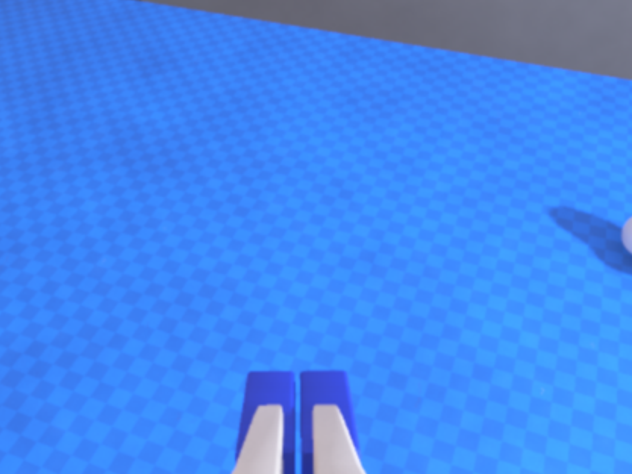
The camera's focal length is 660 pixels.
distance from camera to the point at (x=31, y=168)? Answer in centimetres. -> 39.7 centimeters.
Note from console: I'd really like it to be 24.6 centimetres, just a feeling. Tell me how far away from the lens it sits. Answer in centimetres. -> 39.7 centimeters.
